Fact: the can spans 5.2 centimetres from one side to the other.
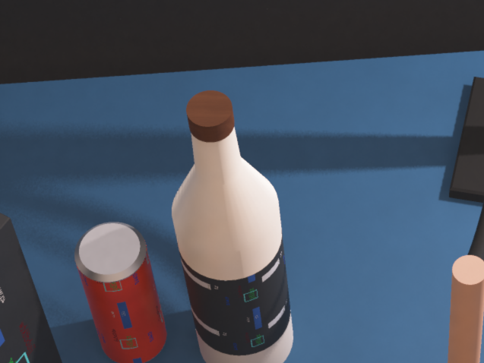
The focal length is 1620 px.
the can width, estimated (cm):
5.2
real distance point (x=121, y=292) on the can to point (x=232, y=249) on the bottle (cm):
11.7
